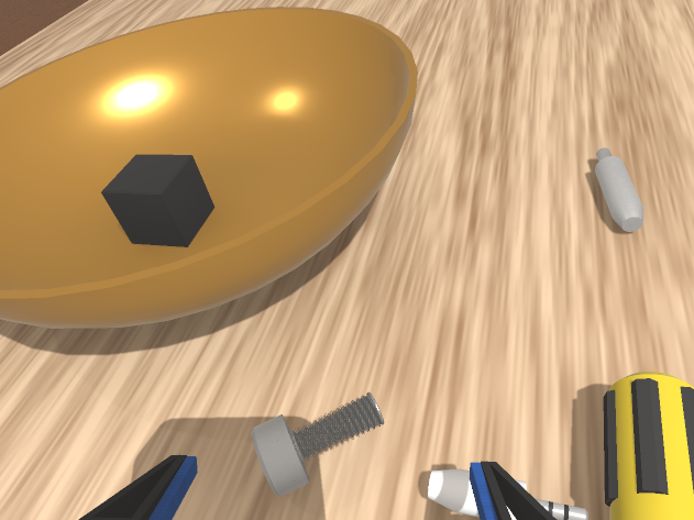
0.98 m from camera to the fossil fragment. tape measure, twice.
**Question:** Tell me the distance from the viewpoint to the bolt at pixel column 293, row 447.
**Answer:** 0.136 m

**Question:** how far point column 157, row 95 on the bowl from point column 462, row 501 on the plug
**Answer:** 0.247 m

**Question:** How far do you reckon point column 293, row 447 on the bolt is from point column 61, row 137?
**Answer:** 0.207 m

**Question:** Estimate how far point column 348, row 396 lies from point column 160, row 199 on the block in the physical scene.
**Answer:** 0.105 m

